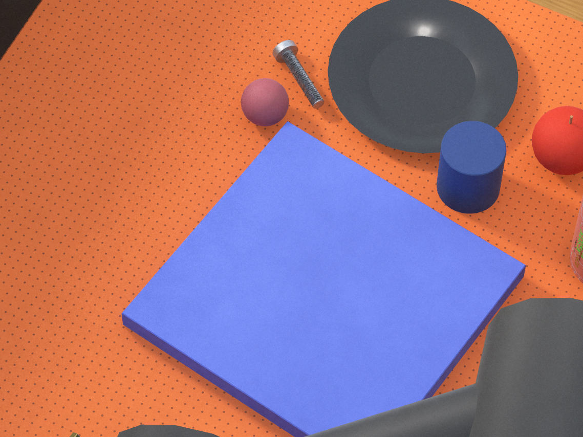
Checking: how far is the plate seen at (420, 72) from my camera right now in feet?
Looks like 6.6 ft.

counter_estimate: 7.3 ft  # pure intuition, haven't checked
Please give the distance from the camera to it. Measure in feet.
6.6 ft.

